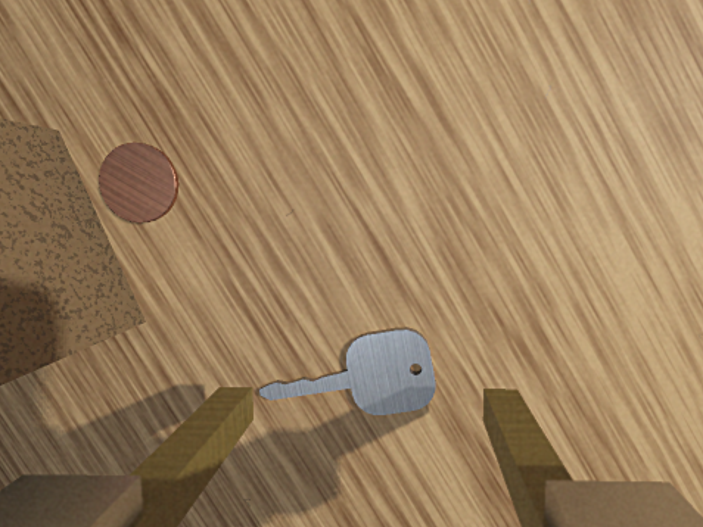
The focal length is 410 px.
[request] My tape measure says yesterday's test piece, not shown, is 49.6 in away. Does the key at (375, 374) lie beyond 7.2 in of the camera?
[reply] No
